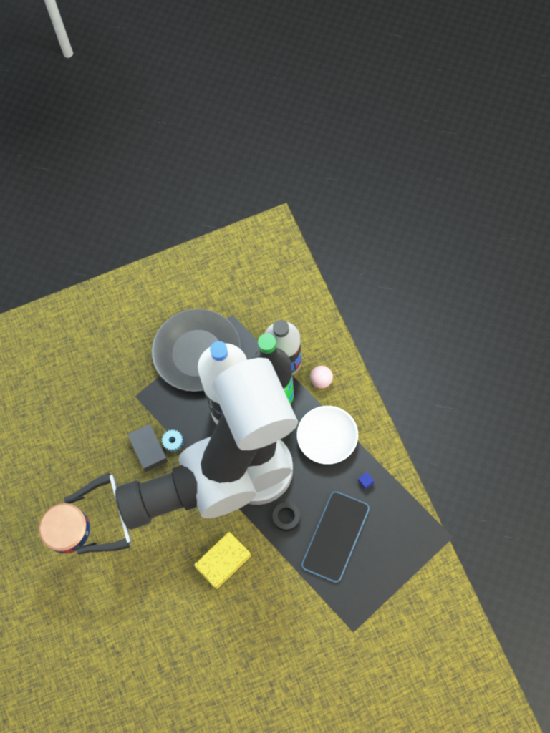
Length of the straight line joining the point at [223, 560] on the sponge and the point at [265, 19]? 1.87 m.
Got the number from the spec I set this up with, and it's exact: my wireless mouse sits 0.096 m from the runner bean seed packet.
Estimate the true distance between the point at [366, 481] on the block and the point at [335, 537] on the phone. 0.12 m.
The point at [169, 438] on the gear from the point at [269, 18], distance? 1.64 m.
